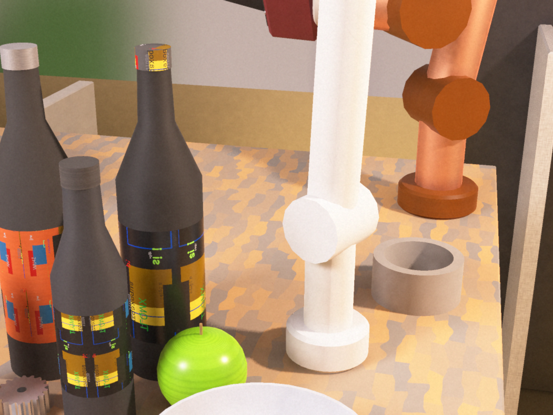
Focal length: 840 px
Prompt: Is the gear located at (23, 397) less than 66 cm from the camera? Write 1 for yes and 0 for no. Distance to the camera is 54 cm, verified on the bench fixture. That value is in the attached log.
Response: 1

